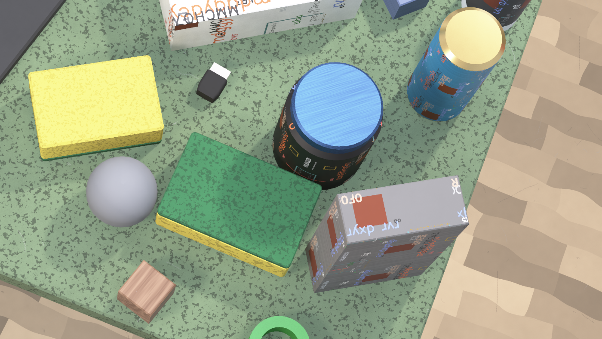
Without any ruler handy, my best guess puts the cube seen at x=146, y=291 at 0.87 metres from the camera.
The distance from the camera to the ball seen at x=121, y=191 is 1.21 metres.
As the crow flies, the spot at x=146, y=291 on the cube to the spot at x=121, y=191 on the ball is 0.08 metres.
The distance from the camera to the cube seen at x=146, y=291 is 1.22 metres.
